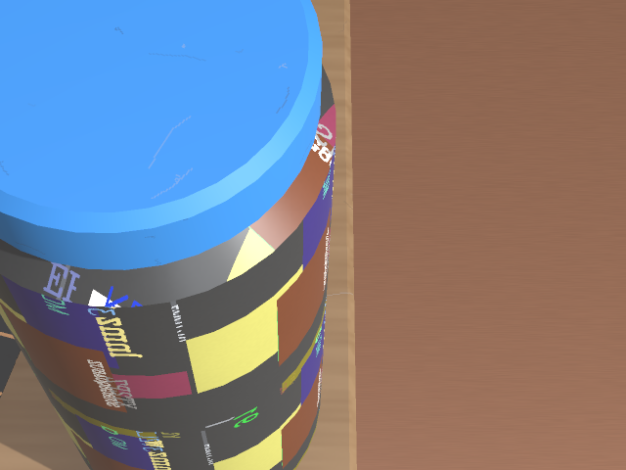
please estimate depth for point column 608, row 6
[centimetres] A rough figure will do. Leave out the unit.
133

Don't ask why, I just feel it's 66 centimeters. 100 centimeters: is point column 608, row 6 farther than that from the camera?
yes

